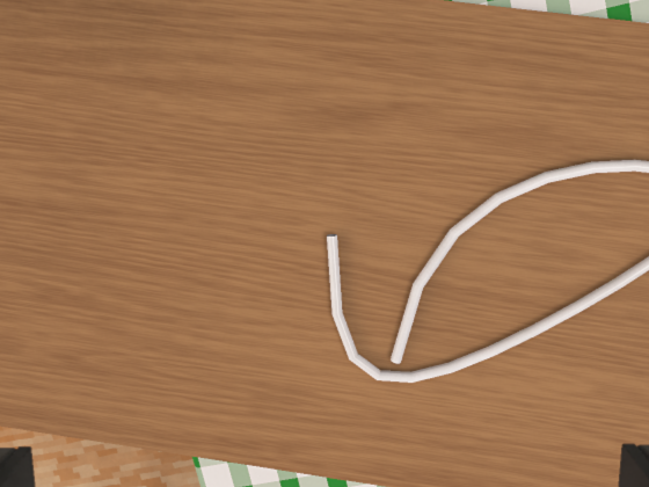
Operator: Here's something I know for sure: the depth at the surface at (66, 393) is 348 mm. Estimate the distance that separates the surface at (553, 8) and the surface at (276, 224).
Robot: 140 mm
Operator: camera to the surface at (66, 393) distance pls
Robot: 348 mm
